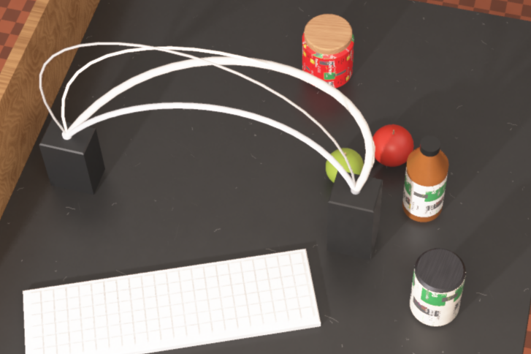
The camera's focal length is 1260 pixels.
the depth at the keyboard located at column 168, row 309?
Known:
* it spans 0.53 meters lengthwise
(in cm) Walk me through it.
True size ≈ 53.0 cm, as given
Opposite edges: (25, 331), (313, 286)
Size in the image = sqrt((313 - 25)^2 + (331 - 286)^2) = 291 px
Depth = focal length * true size / size in the image = 1260 * 53.0 / 291 = 229.5 cm
